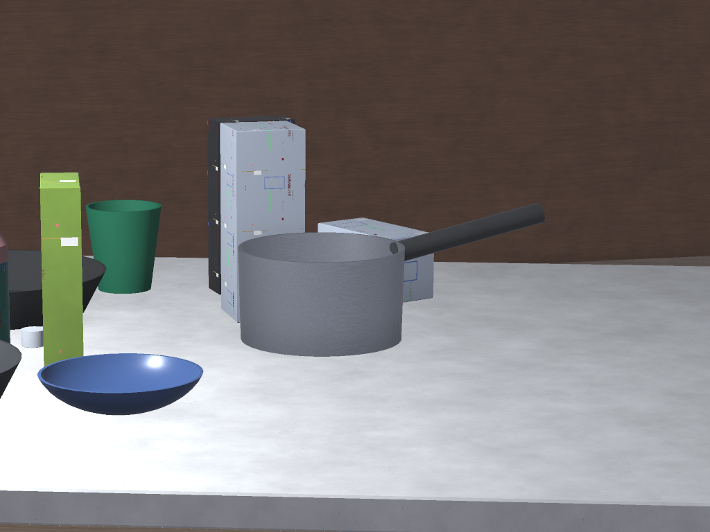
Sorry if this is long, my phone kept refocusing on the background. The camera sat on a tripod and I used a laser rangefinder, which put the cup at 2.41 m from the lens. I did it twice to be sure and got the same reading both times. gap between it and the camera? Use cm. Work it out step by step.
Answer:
Depth ≈ 241.0 cm (given)
There's nothing to calculate: the depth is 241.0 cm.
